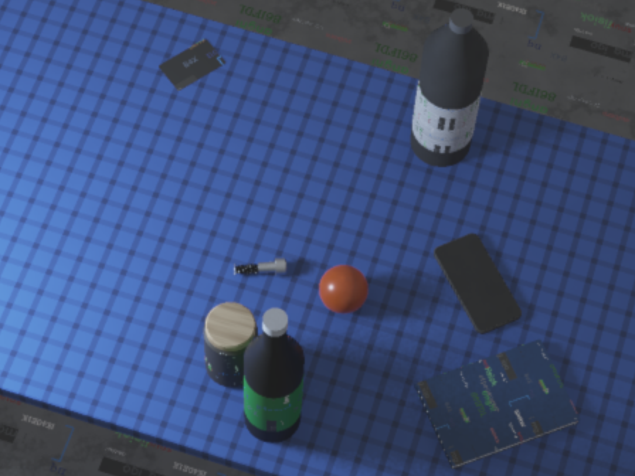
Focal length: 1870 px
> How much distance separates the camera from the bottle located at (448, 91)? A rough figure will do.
2.5 m
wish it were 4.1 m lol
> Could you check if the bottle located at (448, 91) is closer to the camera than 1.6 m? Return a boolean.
false
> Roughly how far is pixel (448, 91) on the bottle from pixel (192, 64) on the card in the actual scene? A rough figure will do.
0.4 m
